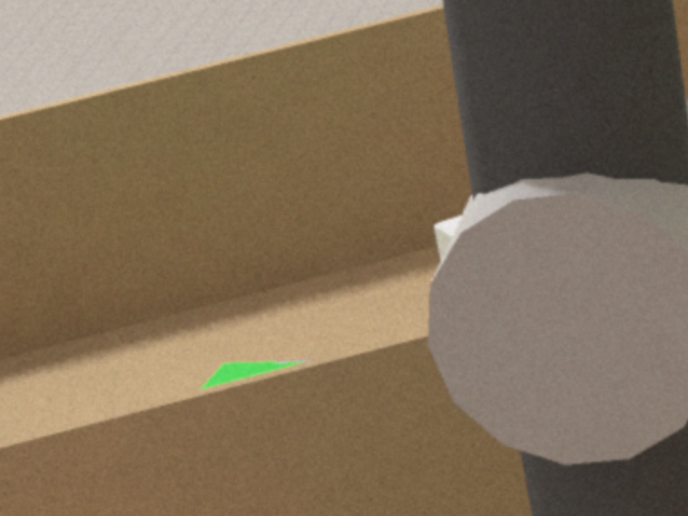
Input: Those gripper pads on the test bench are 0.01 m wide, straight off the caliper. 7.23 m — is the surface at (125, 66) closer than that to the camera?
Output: yes
